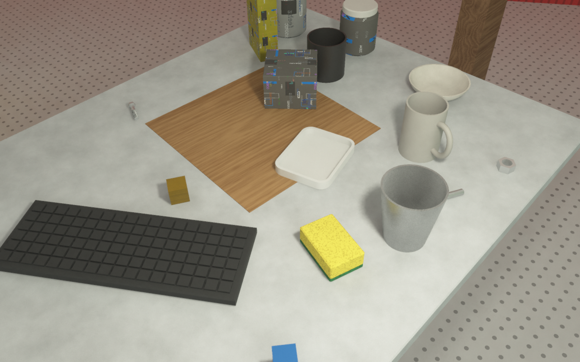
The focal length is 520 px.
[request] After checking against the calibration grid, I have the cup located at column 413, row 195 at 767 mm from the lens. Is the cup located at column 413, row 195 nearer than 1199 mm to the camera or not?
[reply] Yes
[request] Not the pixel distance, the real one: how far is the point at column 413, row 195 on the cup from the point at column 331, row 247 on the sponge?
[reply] Roughly 149 mm
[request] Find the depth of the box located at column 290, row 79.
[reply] Roughly 965 mm
